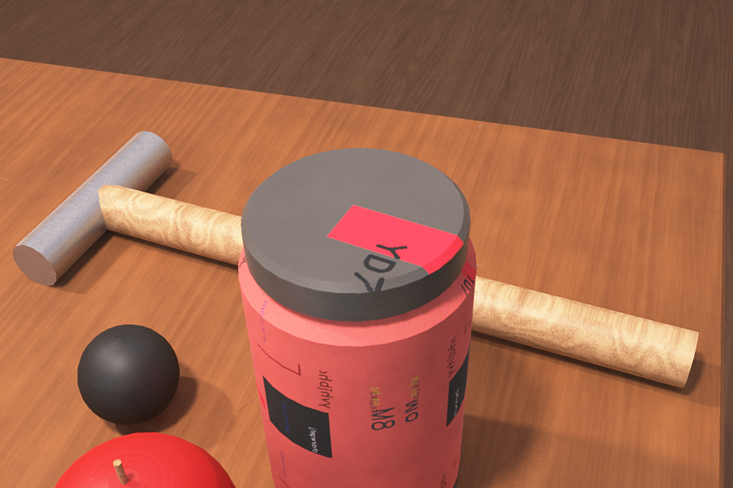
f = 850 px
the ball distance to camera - 34 cm
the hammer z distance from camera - 43 cm
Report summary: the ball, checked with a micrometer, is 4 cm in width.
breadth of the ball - 4 cm
